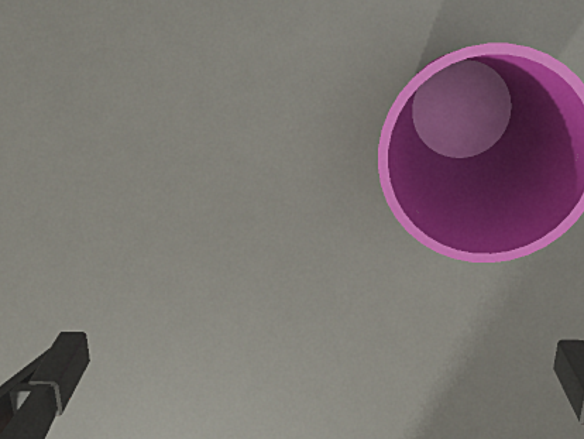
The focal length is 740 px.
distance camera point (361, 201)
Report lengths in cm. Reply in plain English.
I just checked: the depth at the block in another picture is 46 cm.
I'd estimate 33 cm.
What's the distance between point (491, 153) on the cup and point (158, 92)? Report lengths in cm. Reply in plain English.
About 14.5 cm.
